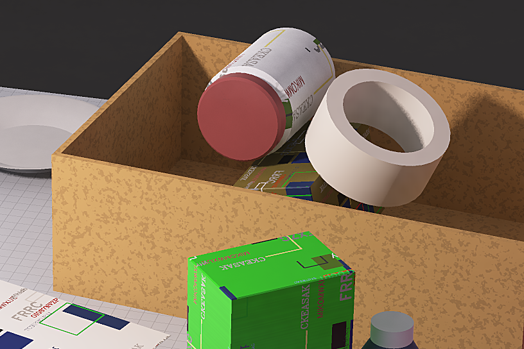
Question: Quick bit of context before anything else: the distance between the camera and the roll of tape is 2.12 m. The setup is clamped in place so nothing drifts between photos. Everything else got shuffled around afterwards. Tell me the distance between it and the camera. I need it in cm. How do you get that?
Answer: Distance ≈ 212.0 cm (from the question)
No estimate is needed, so the answer is 212.0 cm.
